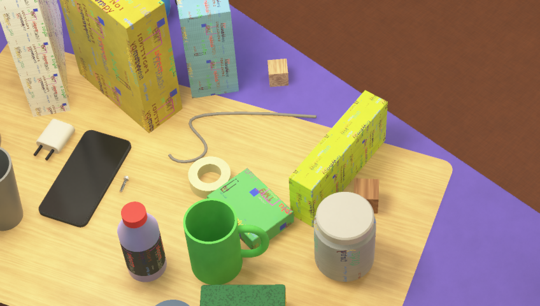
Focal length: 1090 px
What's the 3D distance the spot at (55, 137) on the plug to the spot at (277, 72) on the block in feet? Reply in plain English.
A straight line from the spot at (55, 137) on the plug to the spot at (277, 72) on the block would be 1.1 feet long.
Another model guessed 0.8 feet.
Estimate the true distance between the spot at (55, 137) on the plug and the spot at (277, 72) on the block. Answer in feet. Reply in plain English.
Between the spot at (55, 137) on the plug and the spot at (277, 72) on the block, the distance is 1.1 feet.
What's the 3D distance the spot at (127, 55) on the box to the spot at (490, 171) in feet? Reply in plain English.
The Euclidean distance from the spot at (127, 55) on the box to the spot at (490, 171) measures 3.6 feet.
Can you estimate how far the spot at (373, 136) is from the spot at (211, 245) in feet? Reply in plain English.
Measured in 3D, the distance from the spot at (211, 245) to the spot at (373, 136) is 0.9 feet.
